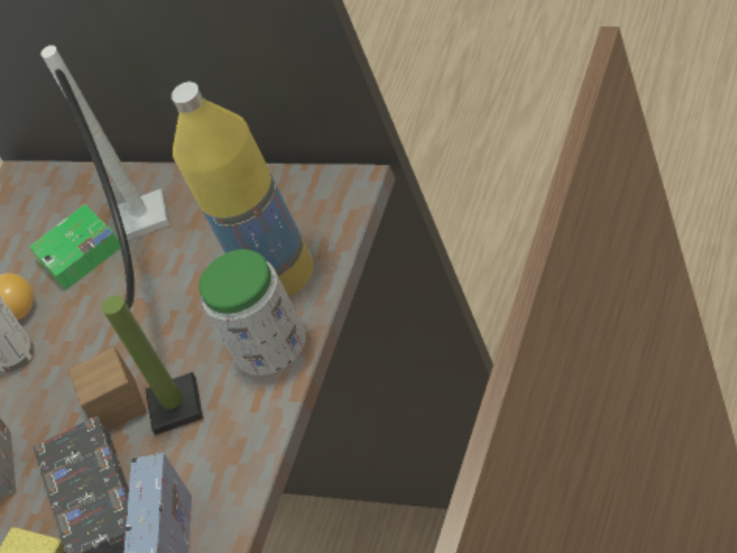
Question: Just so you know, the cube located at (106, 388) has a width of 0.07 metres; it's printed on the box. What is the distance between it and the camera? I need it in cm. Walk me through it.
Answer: True size = 7.0 cm (as stated)
Opposite edges: (80, 404), (133, 377)
Size in the image = √((133 − 80)² + (404 − 377)²) = 59 px
Focal length ≈ 2090 px
Depth = focal length × true size / size in the image = 2090 × 7.0 / 59 = 248.0 cm
